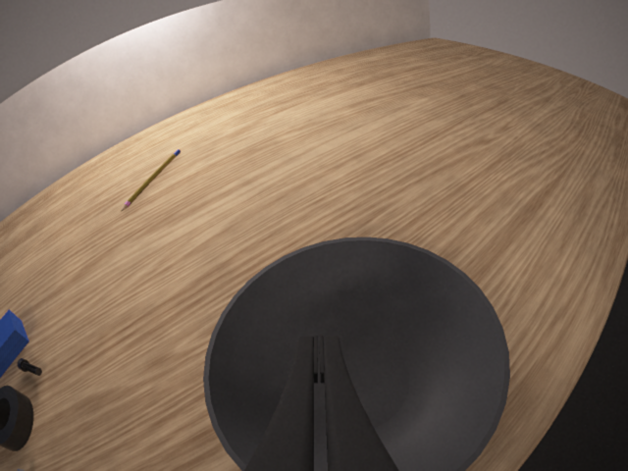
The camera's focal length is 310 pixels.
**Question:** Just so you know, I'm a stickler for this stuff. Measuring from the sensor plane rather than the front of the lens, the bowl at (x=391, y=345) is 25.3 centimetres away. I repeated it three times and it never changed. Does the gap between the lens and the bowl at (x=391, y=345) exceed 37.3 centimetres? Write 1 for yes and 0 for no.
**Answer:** 0

